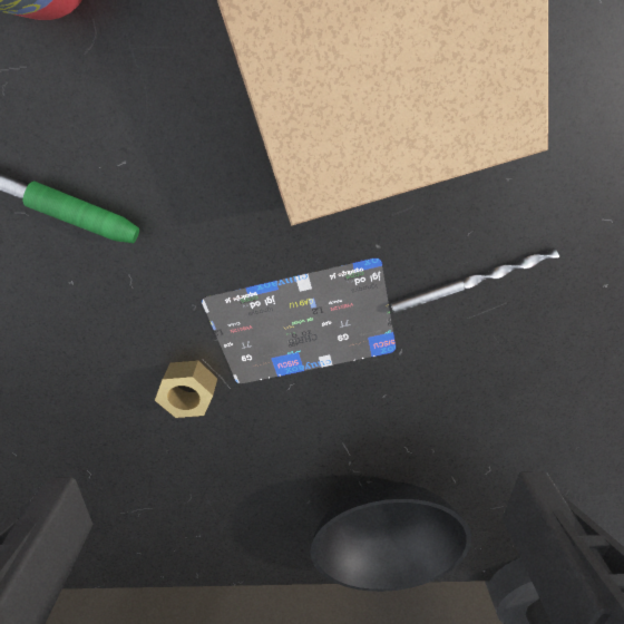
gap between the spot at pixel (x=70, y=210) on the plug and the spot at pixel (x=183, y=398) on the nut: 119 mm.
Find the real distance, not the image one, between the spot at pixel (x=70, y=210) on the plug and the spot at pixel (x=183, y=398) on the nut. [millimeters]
119 mm
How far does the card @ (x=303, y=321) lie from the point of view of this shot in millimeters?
223 mm
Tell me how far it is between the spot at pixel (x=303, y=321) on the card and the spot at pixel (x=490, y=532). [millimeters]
254 mm
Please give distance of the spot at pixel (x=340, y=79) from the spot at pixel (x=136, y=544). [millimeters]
358 mm
